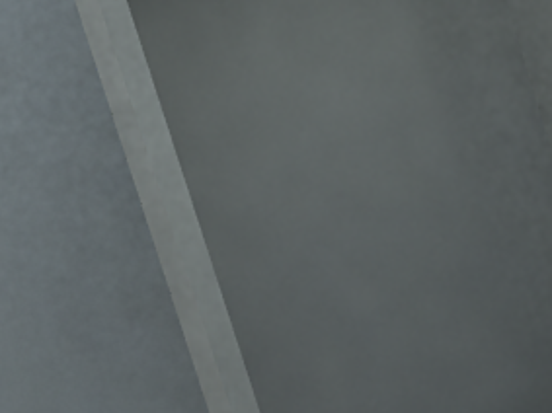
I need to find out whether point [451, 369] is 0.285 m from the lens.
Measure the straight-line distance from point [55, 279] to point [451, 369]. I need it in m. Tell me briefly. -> 0.097 m or so.
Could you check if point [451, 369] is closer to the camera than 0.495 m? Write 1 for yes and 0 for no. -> 1
